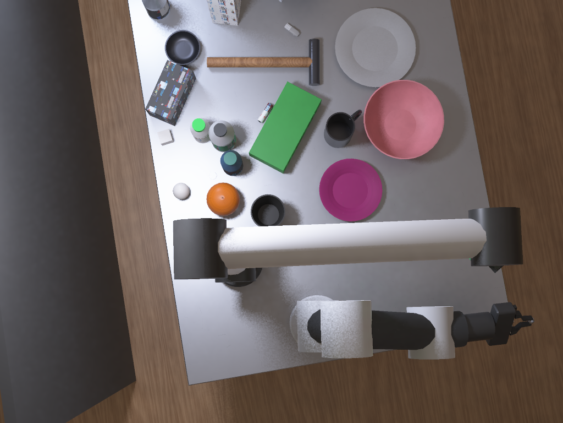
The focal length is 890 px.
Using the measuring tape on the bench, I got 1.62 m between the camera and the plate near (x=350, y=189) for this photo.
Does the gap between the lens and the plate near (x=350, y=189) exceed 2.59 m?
nope
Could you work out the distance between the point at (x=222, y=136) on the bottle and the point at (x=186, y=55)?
0.21 m
